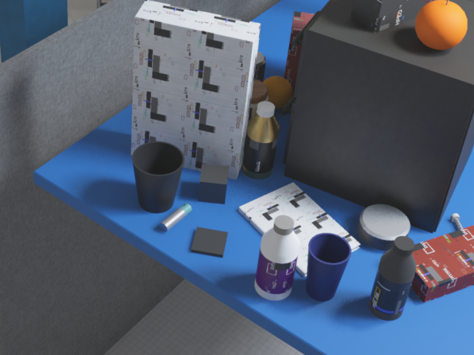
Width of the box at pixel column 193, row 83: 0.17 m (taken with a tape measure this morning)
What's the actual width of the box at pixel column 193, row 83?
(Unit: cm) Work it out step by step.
True size ≈ 17.0 cm (as stated)
Answer: 17.0 cm
